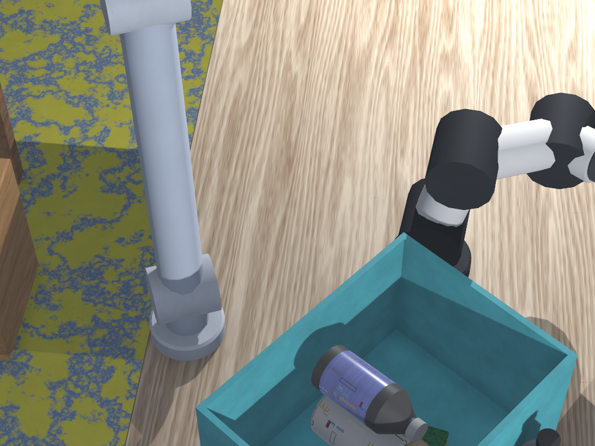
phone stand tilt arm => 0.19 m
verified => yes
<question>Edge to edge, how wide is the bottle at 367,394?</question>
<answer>Roughly 0.07 m.</answer>
